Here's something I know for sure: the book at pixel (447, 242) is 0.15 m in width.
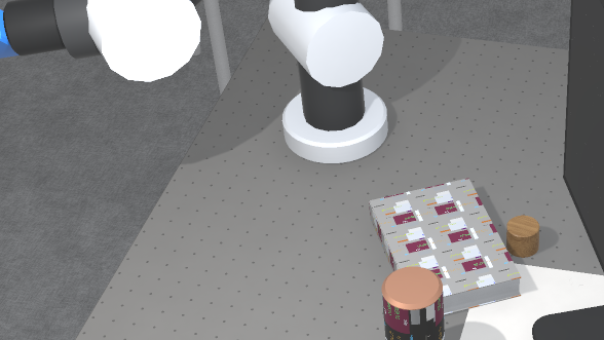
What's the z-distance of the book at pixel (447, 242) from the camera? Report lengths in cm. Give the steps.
Real size ≈ 15.0 cm (as stated)
Edge pixels: (392, 270), (493, 227)
Size in pixels = √((493 − 392)² + (270 − 227)²) = 110 px
Focal length ≈ 1330 px
Distance = focal length × real size ÷ size in pixels = 1330 × 15.0 ÷ 110 = 181.4 cm
